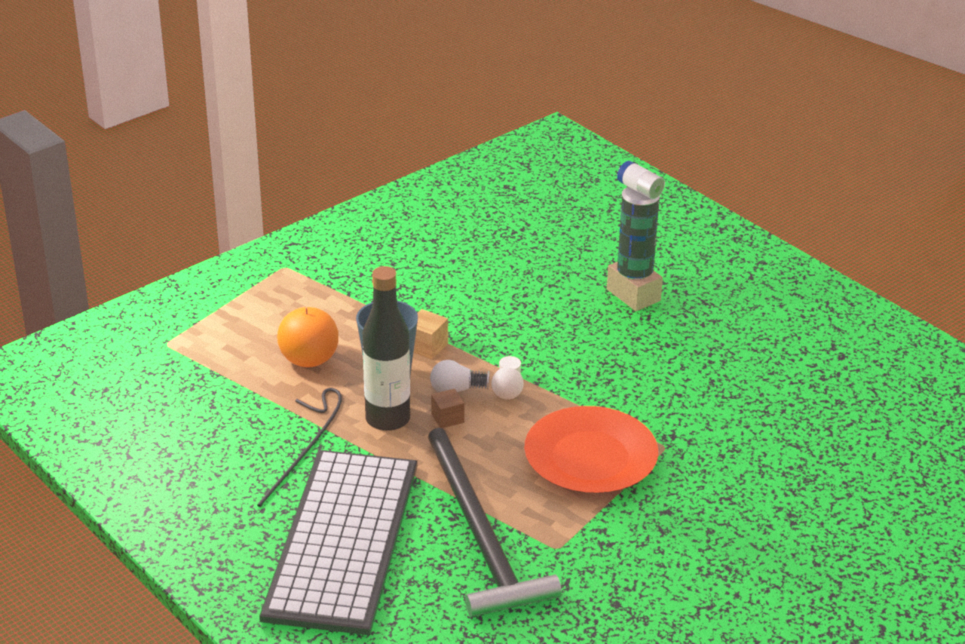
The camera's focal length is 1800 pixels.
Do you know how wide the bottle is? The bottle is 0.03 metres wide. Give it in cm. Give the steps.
Physical size = 3.0 cm (from the question)
So the width is 3.0 cm.
